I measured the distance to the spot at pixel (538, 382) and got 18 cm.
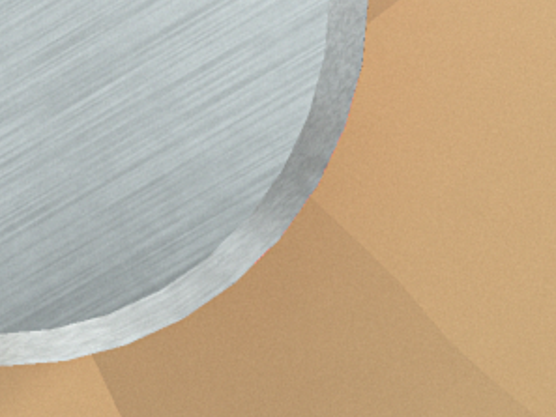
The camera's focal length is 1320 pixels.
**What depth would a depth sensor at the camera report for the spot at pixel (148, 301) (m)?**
0.097 m from the camera.

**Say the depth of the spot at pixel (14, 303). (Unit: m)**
The depth is 0.096 m.

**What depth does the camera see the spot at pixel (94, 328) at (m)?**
Depth: 0.097 m.

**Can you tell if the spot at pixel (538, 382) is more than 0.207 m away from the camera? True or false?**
False.

